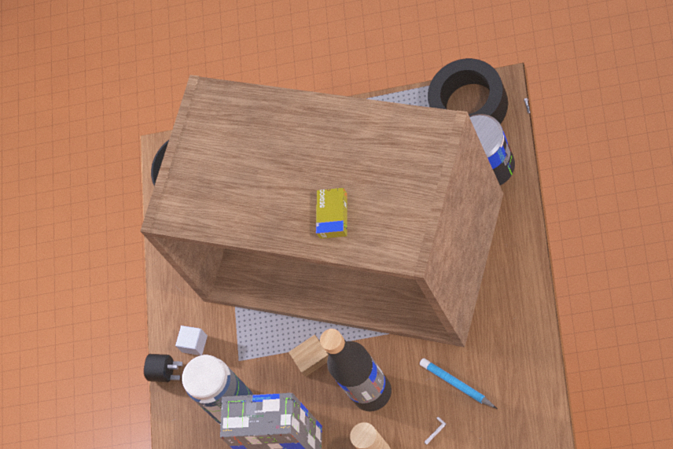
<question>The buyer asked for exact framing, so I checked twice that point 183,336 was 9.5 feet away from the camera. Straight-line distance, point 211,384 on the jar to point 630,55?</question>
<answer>about 4.7 feet</answer>
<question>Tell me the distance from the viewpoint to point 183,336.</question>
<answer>9.5 feet</answer>
